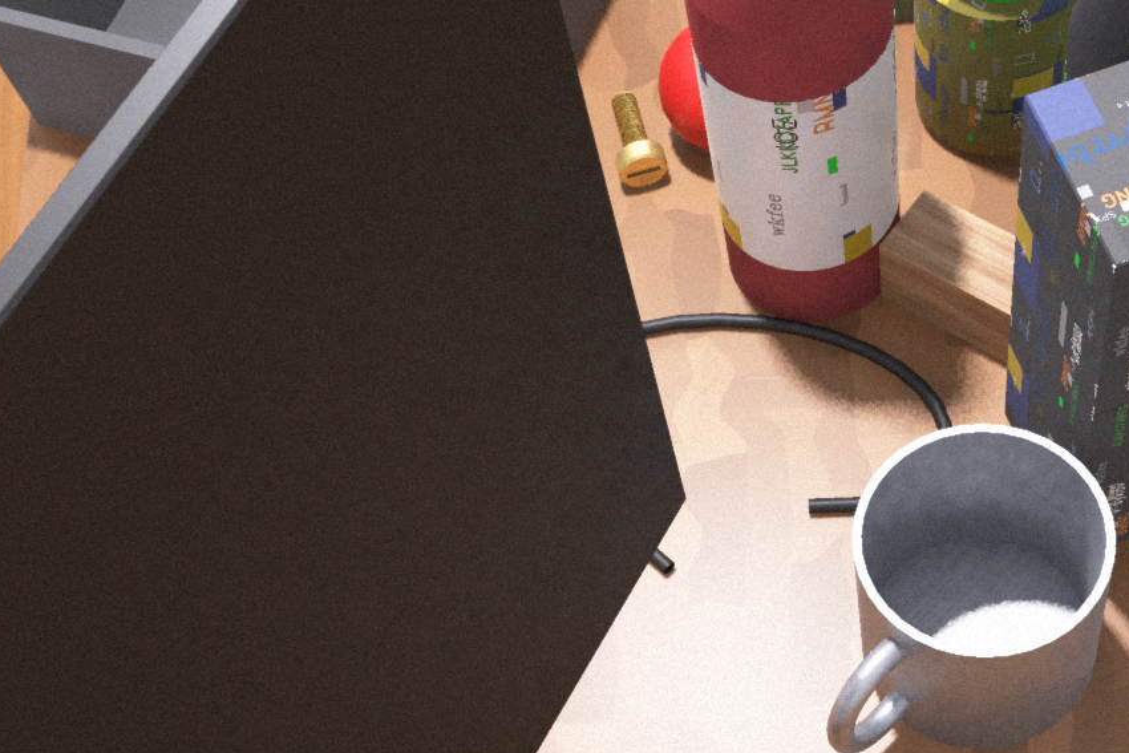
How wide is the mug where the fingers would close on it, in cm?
8.6 cm
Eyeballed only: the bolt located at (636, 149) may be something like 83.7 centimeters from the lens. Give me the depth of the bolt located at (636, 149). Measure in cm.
86.1 cm
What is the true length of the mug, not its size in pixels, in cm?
12.5 cm
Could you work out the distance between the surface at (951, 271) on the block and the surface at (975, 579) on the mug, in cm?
12.8 cm
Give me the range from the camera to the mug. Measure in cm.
76.4 cm
